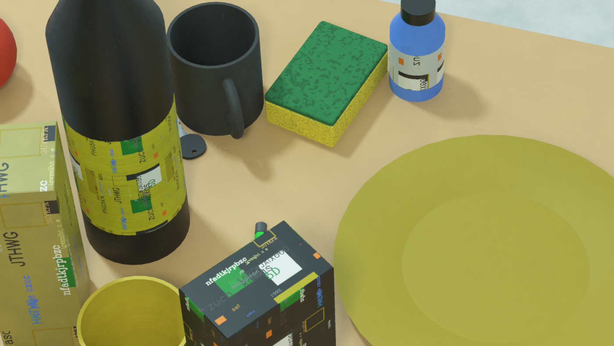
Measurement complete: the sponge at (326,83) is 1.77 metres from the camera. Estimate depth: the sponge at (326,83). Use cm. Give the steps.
Distance from the camera ≈ 177.0 cm (as stated)
Answer: 177.0 cm
